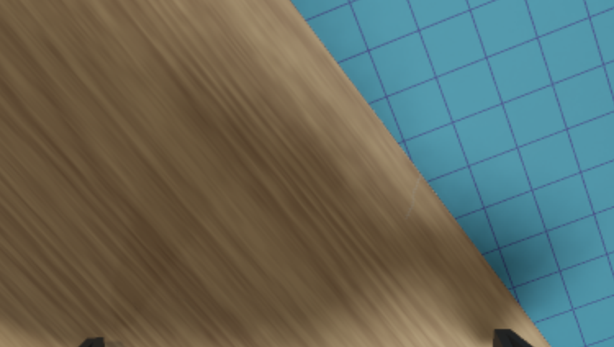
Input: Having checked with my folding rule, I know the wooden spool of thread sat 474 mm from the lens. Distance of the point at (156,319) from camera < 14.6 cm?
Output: no
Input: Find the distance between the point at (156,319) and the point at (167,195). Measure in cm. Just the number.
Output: 2.8
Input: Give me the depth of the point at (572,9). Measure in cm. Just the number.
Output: 16.5
